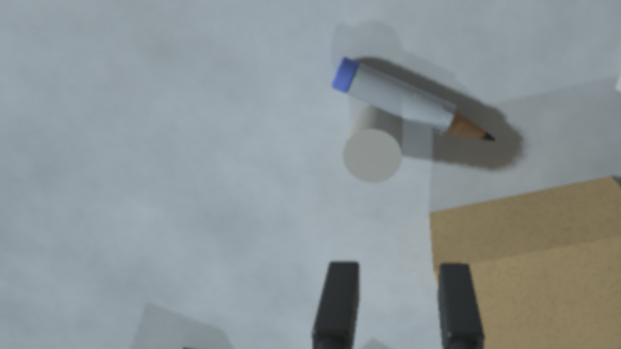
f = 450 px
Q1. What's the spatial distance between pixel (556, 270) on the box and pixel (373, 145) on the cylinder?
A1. around 114 mm

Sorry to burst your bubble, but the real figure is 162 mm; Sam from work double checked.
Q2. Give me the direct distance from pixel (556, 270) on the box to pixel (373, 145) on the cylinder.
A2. 162 mm

